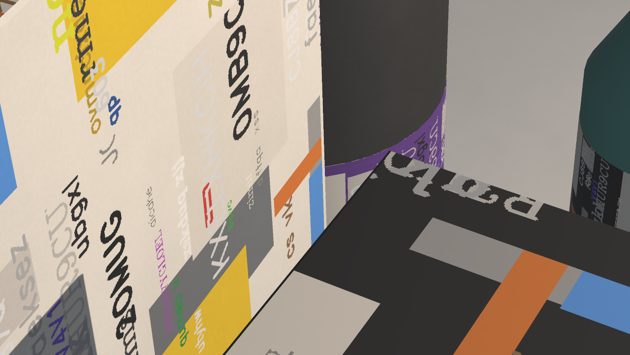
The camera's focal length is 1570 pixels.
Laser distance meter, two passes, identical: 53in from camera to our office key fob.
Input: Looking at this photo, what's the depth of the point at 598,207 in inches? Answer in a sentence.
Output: The camera sees the point at 598,207 at a depth of 20.9in.
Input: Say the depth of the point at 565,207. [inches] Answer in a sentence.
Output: The range from the camera to the point at 565,207 is 25.9in.
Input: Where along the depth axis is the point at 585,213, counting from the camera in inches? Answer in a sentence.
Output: The z-distance from the camera to the point at 585,213 is 21.2in.
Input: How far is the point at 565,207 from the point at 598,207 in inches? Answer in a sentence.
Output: In the real scene, the point at 565,207 and the point at 598,207 are separated by 5.1in, point to point.
